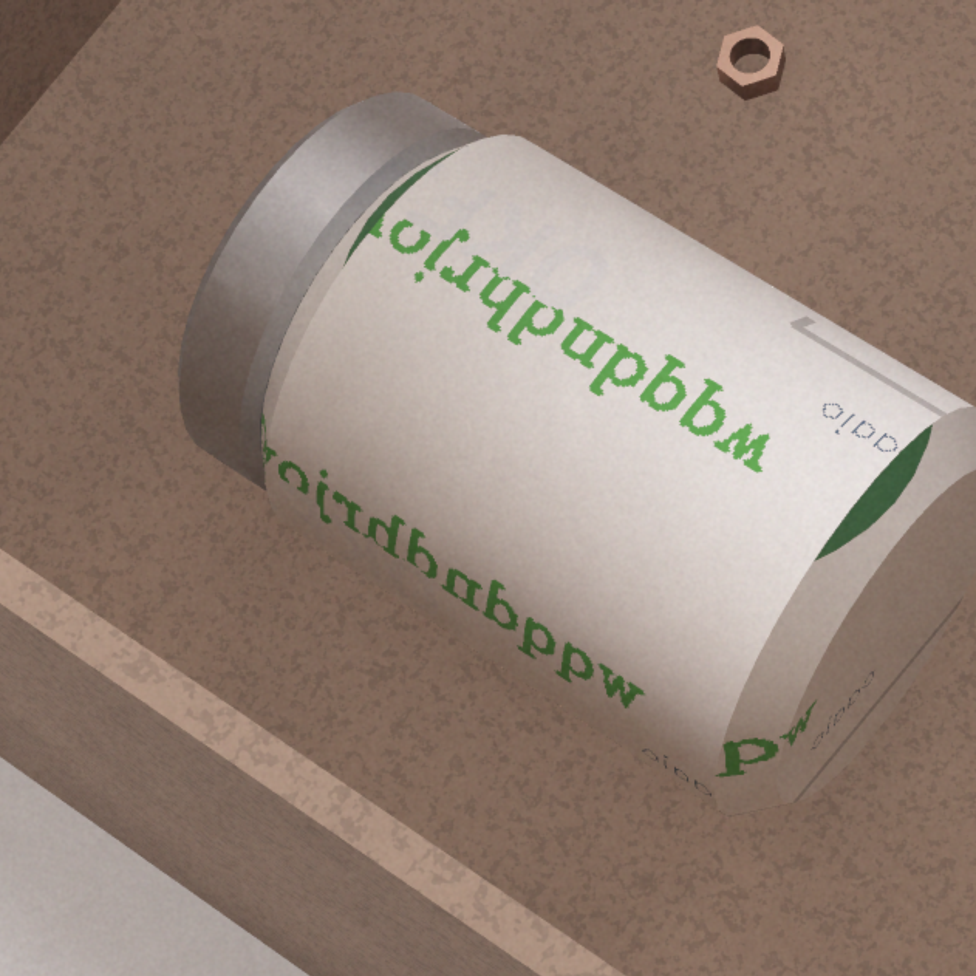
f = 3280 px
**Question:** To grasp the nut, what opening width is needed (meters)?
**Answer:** 0.011

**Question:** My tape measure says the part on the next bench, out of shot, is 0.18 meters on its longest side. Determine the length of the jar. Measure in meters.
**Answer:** 0.115

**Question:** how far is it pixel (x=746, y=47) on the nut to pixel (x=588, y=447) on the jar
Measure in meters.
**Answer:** 0.115

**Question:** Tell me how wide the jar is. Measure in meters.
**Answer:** 0.064

